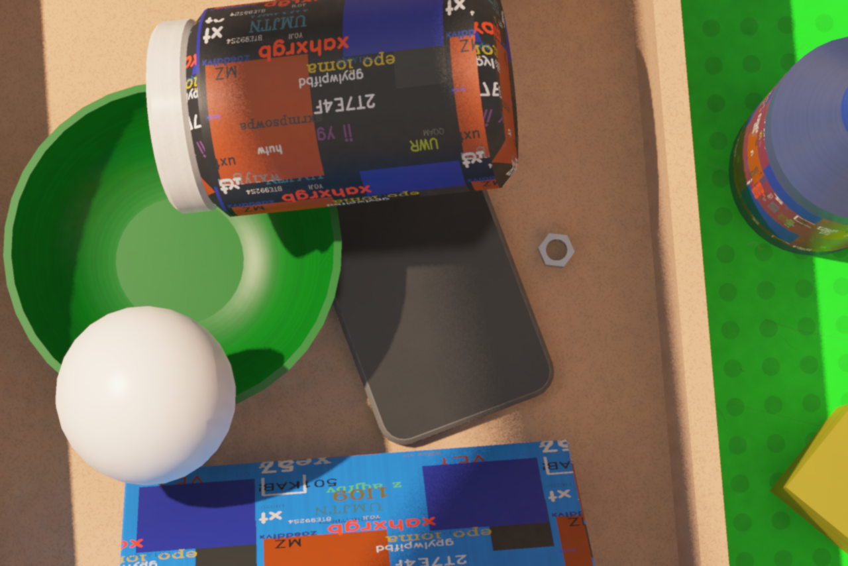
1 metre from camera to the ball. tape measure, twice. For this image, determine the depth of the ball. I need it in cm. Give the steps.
Depth = 100.0 cm (given)
No estimate is needed, so the answer is 100.0 cm.
